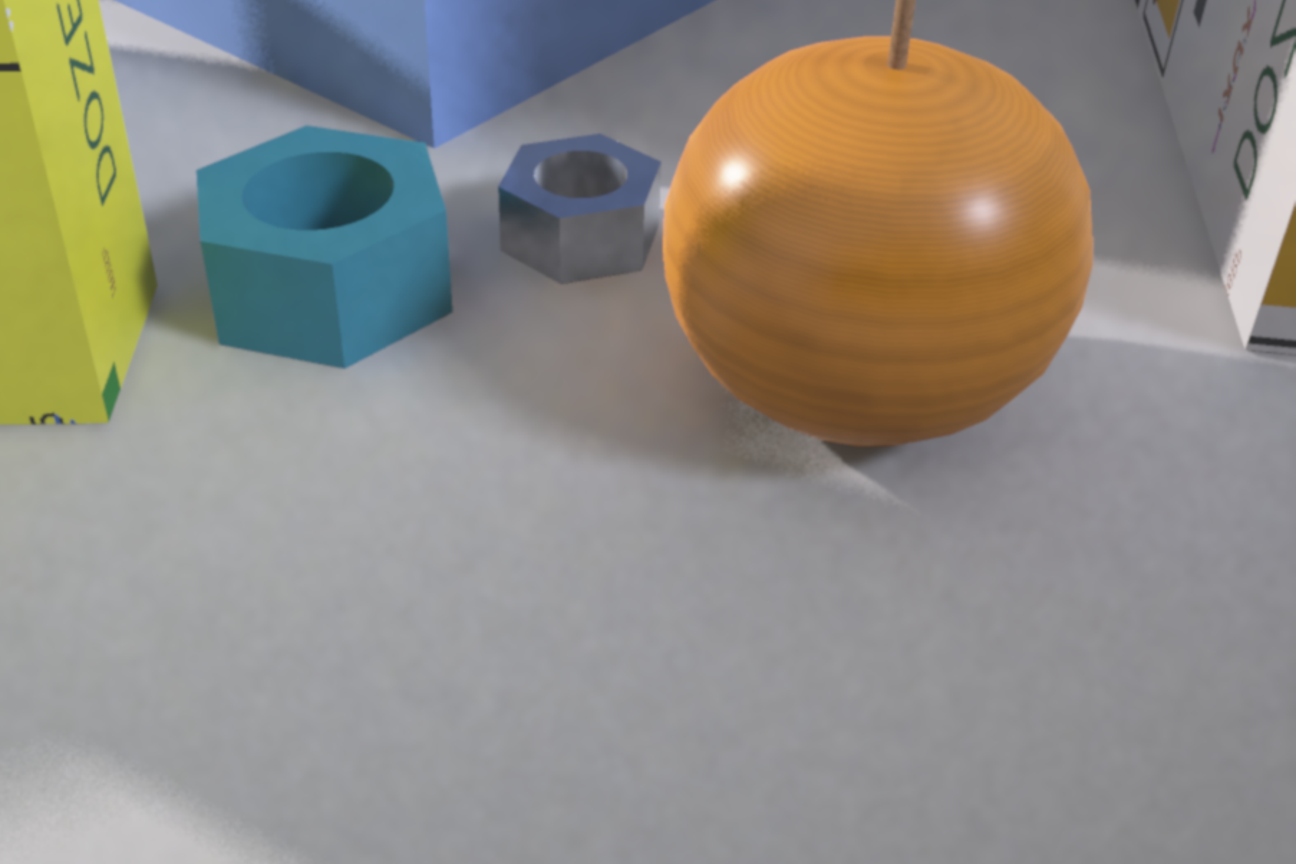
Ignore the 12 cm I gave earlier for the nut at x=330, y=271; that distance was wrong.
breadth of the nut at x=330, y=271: 3.8 cm
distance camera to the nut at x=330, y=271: 22.2 cm
